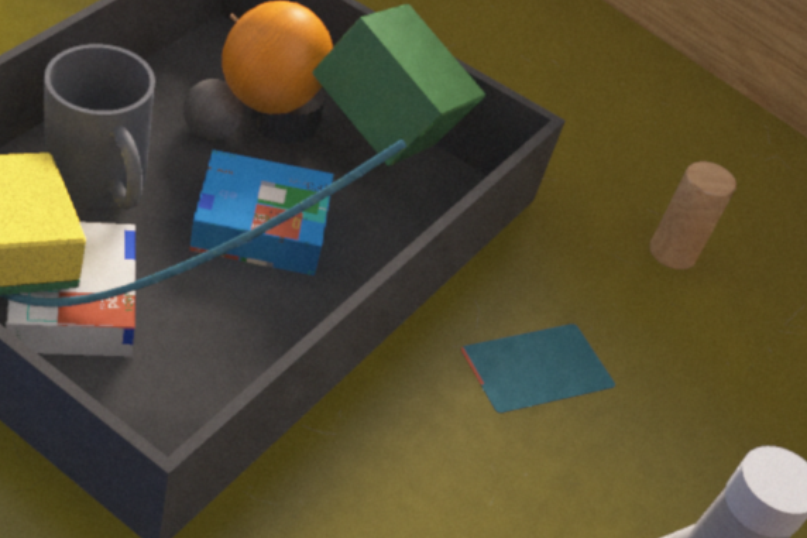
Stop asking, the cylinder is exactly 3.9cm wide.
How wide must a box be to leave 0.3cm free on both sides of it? That would be 4.5cm.
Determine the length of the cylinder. 9cm.
